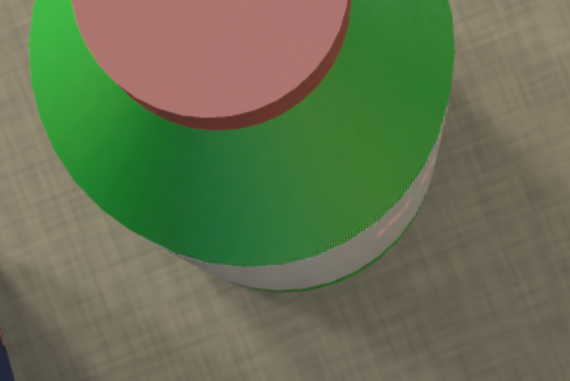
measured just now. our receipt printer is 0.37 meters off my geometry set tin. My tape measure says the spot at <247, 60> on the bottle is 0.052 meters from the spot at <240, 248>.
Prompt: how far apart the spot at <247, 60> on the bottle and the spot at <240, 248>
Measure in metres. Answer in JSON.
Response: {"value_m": 0.052}

